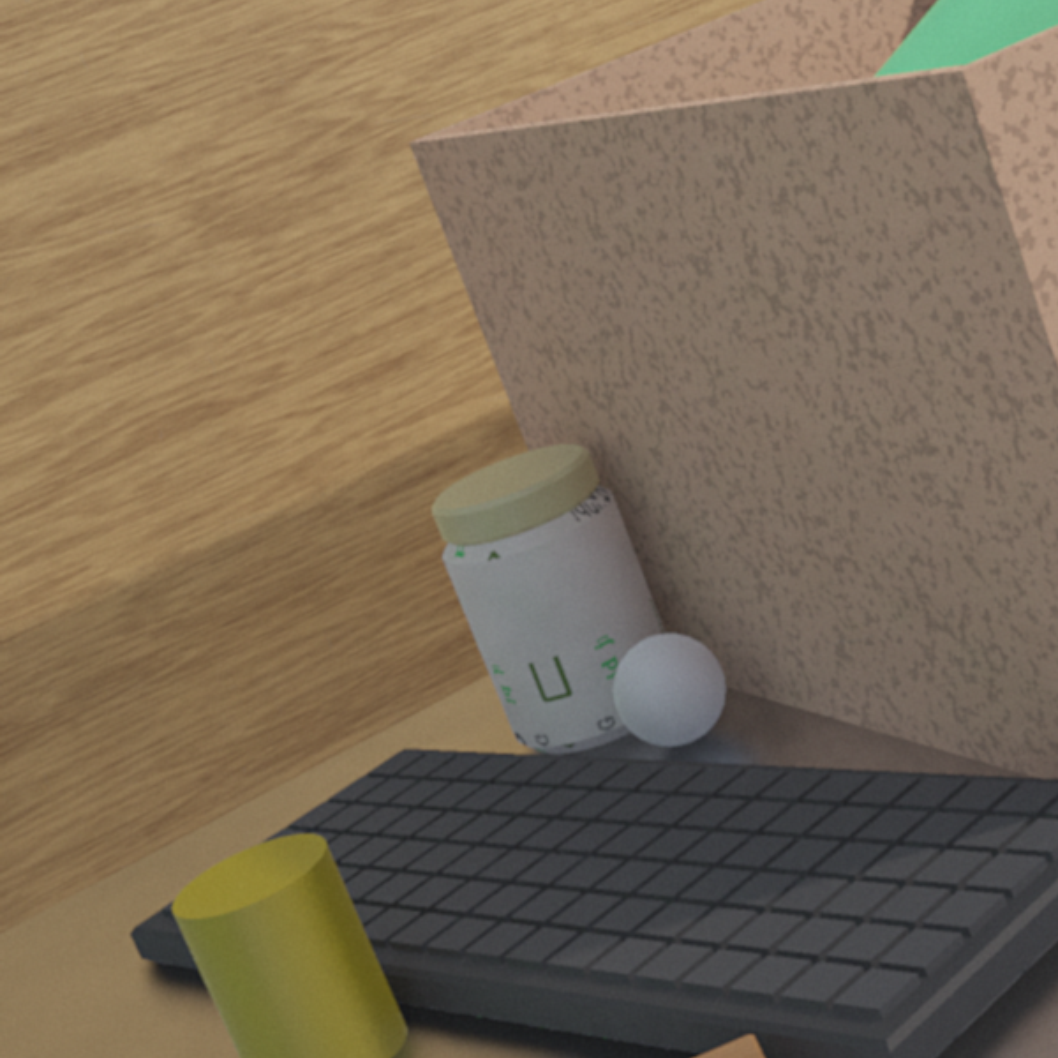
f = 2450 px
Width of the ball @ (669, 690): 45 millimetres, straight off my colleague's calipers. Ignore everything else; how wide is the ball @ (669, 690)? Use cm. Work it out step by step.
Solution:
Real span = 4.5 cm (given)
There's nothing to calculate: the width is 4.5 cm.
